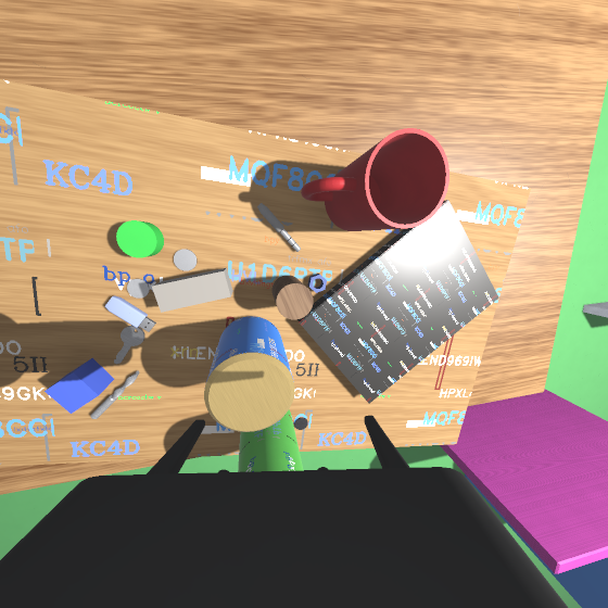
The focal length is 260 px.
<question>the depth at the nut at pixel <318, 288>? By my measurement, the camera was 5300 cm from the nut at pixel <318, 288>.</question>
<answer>Roughly 31 cm. The 5300 cm figure must have the wrong number or unit.</answer>
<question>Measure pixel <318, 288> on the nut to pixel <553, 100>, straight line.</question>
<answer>36 cm</answer>
